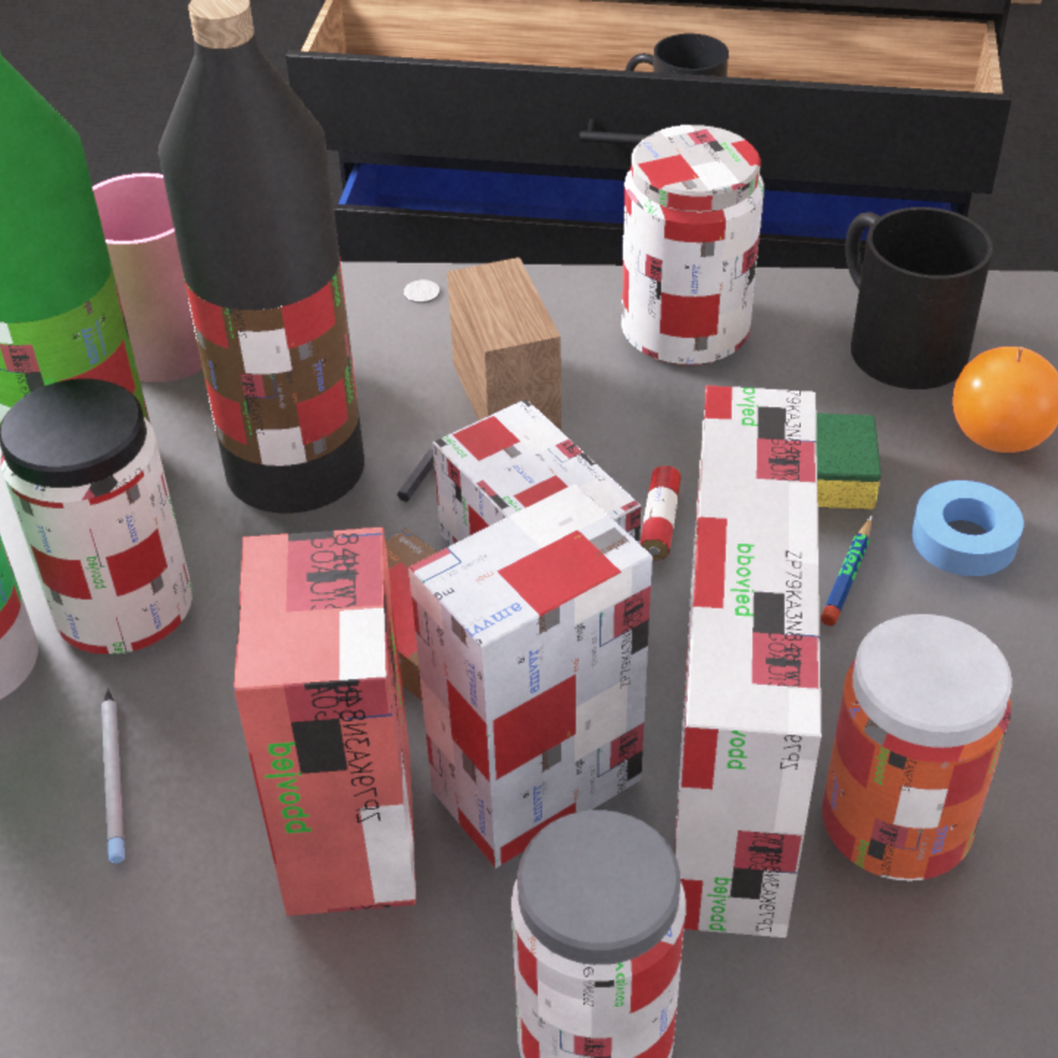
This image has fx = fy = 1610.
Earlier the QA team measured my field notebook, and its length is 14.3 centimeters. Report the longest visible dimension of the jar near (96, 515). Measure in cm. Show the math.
Depth ~ 87.5 cm
Edges: (54, 382), (143, 647)
Size in the image = sqrt((143 - 54)**2 + (647 - 382)**2) = 280 px
Actual size = depth * size in the image / focal length = 87.5 * 280 / 1610 = 15.2 cm
